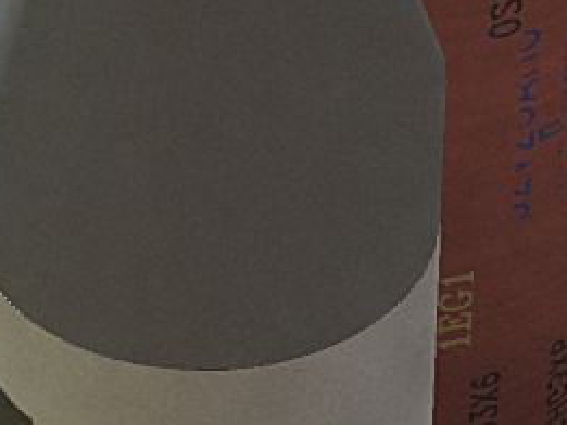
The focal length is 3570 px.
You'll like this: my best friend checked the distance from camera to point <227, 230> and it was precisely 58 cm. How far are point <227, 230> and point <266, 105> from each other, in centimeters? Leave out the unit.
2.2
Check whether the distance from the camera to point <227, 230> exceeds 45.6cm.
yes
